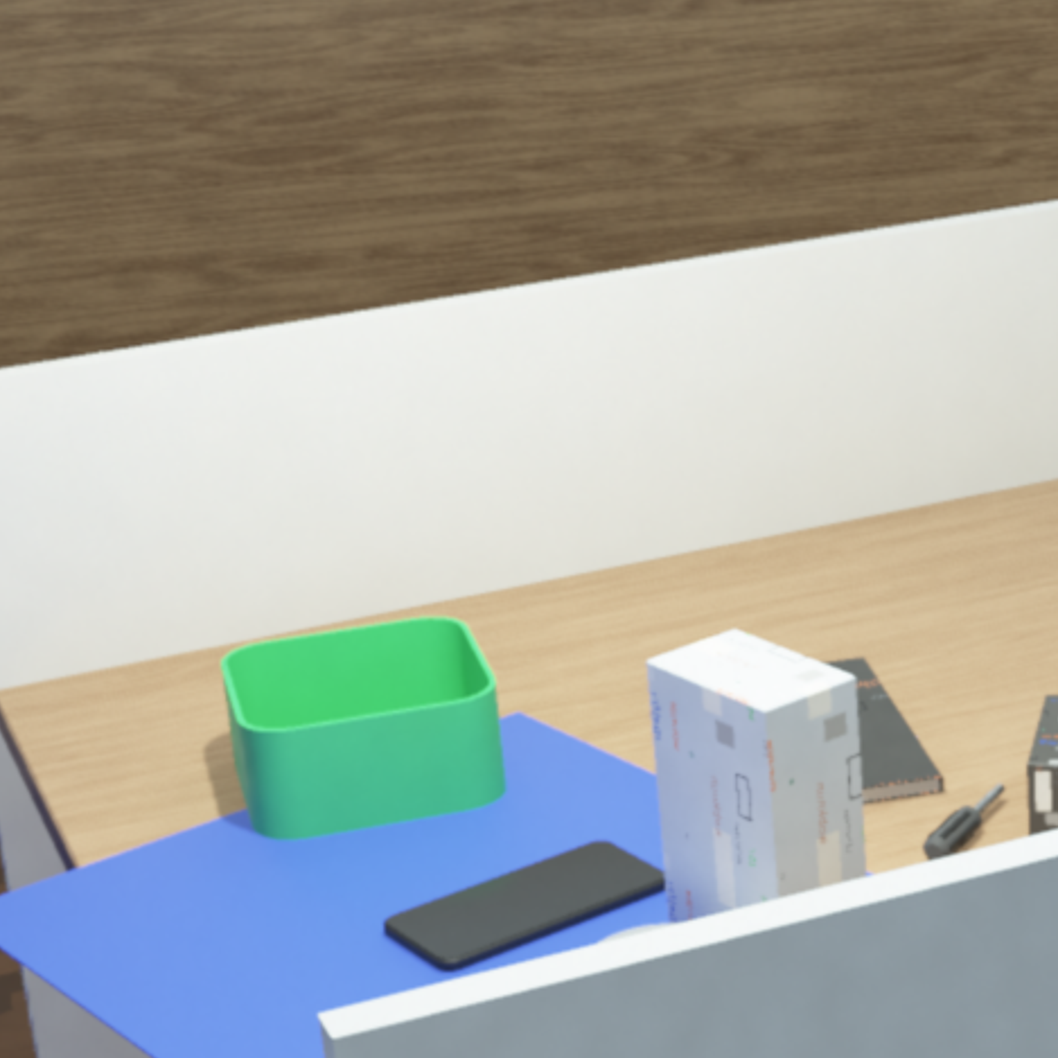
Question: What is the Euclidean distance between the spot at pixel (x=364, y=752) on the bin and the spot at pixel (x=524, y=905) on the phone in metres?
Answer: 0.17m

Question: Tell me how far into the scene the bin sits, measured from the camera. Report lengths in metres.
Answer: 1.76m

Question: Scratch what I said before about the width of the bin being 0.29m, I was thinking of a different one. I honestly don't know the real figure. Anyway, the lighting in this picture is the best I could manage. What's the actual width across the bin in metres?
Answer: 0.16m

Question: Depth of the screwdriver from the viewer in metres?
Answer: 1.7m

